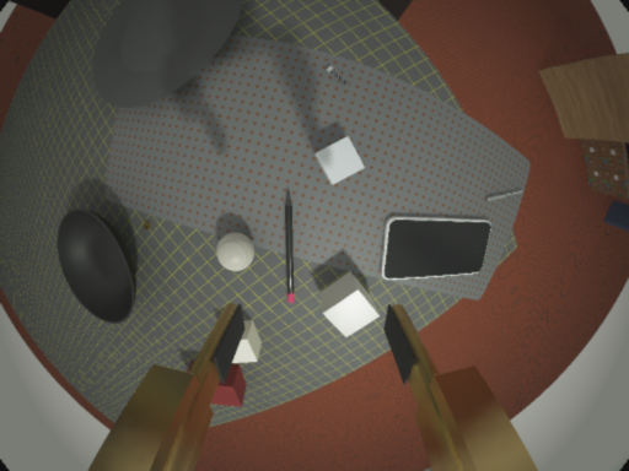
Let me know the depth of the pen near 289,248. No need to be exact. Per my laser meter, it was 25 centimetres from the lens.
The depth is 25 centimetres.

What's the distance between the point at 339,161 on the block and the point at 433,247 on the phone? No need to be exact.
Straight line: 15 centimetres.

